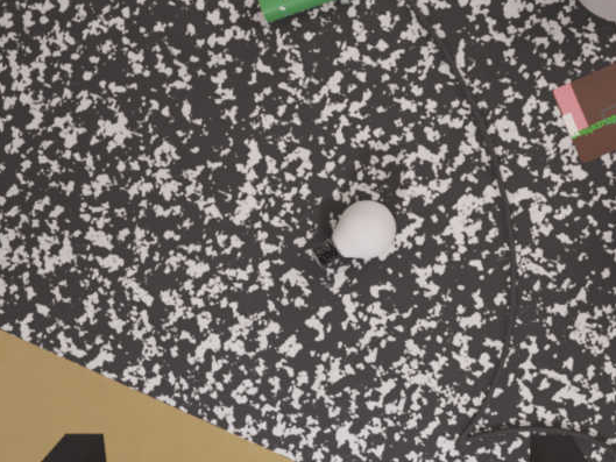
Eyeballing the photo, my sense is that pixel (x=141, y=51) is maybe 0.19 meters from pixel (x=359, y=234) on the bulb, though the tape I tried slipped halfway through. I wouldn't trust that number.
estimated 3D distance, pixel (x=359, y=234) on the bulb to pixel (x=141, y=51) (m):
0.21
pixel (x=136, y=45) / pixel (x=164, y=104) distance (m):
0.05
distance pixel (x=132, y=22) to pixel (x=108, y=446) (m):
0.95
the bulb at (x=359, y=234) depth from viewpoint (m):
0.37
